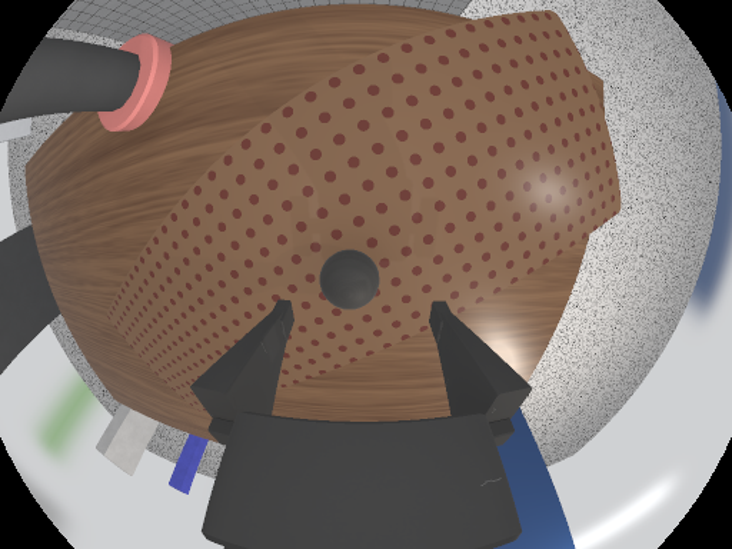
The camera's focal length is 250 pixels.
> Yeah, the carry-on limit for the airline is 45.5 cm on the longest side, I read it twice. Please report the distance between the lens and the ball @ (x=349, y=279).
14.5 cm
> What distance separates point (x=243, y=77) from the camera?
11.9 cm
